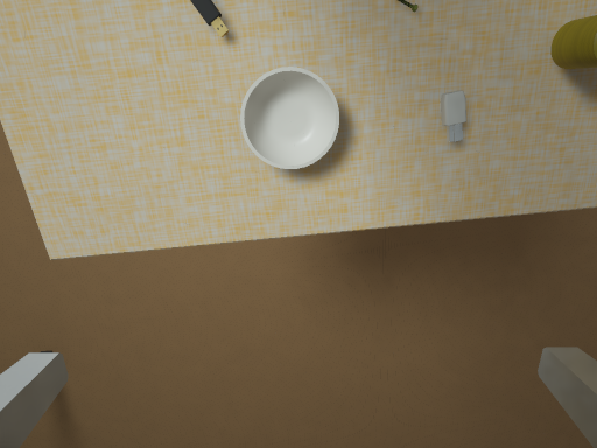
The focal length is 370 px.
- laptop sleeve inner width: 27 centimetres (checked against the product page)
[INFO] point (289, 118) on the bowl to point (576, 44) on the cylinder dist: 23.1 centimetres
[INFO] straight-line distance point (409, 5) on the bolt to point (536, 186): 20.8 centimetres
